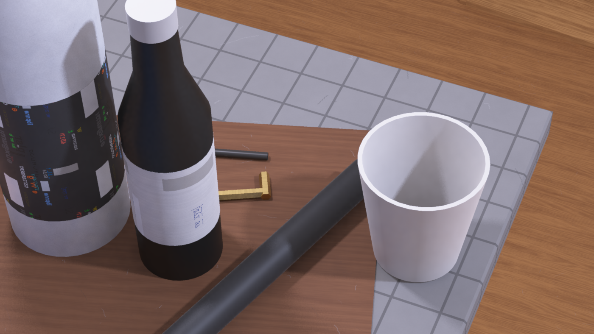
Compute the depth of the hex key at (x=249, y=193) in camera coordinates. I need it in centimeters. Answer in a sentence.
That's 98.6cm.
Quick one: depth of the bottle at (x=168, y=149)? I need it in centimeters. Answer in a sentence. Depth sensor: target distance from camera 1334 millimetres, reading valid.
It's 133.4cm away.
